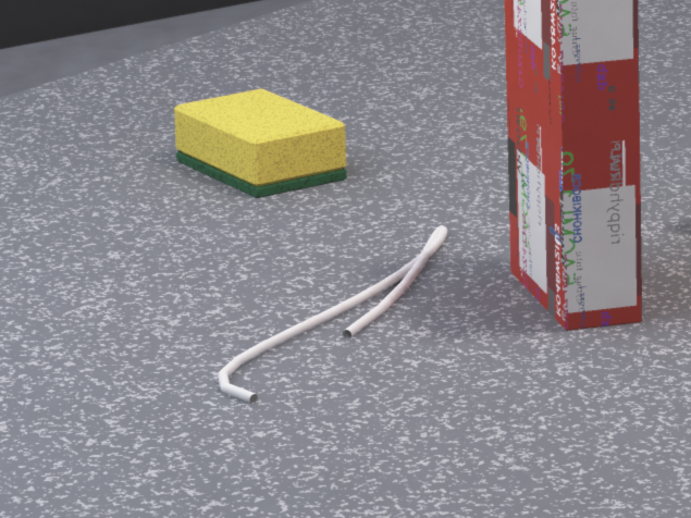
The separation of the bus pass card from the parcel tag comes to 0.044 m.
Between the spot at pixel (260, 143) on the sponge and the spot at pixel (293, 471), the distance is 0.41 m.
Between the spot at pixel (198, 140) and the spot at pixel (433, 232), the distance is 0.18 m.
